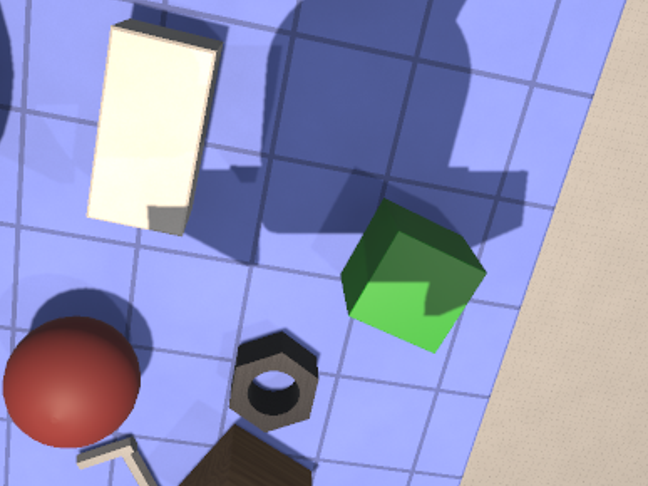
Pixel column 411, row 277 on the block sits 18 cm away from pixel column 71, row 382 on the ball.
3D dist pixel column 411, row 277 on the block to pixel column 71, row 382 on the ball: 18 cm
